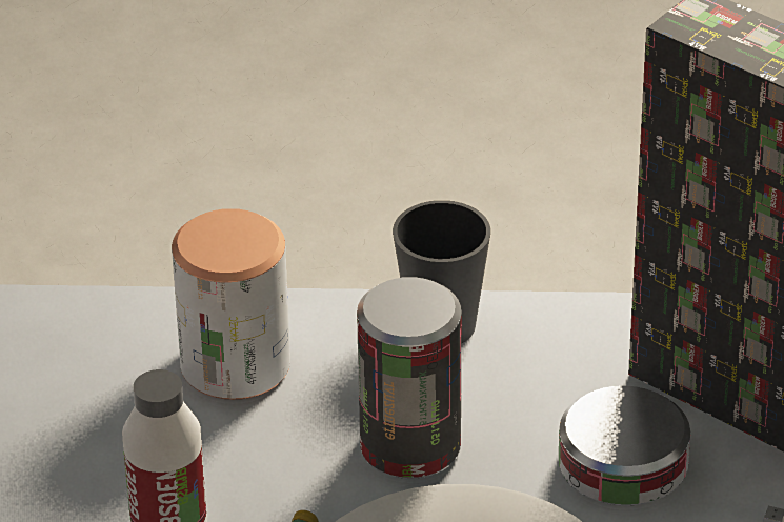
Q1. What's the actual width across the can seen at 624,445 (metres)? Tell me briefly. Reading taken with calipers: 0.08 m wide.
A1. 0.08 m wide.

